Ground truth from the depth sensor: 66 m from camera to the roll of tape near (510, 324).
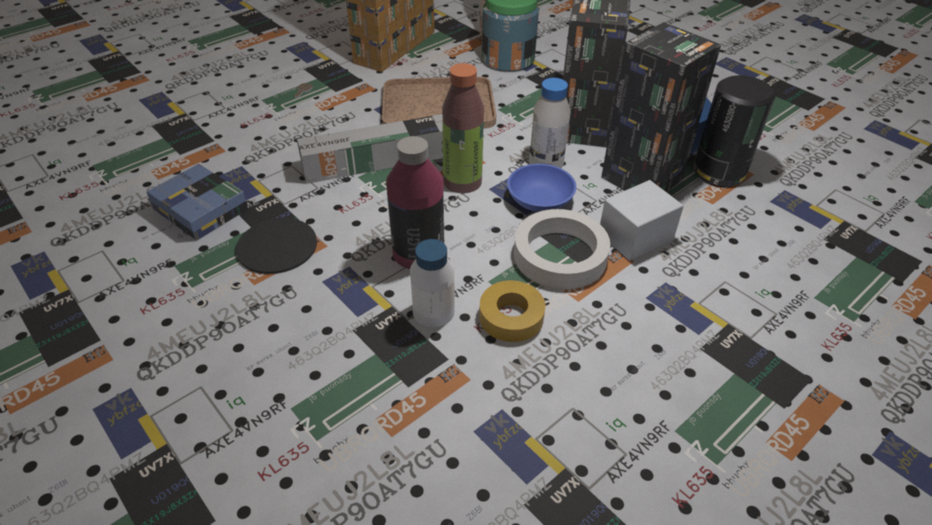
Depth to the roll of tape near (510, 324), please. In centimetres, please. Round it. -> Roughly 66 centimeters. The 66 m figure must have the wrong number or unit.
